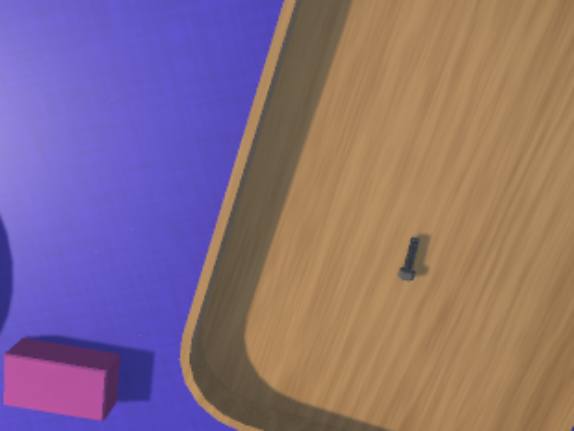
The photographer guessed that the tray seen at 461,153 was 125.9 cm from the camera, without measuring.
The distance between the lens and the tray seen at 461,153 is 31.4 cm.
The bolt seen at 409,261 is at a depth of 32.9 cm.
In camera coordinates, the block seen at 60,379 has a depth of 36.7 cm.
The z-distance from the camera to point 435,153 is 31.6 cm.
